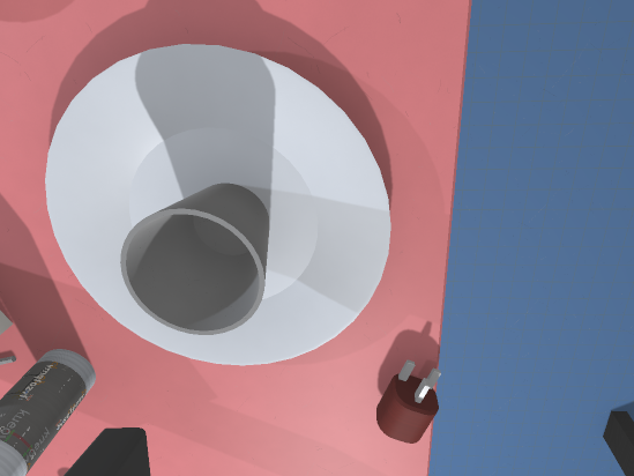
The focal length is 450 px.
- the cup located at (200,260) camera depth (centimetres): 30.7
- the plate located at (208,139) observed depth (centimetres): 29
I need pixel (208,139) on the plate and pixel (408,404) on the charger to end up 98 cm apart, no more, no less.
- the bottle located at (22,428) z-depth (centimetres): 32
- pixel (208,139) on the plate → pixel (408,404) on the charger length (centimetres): 23.6
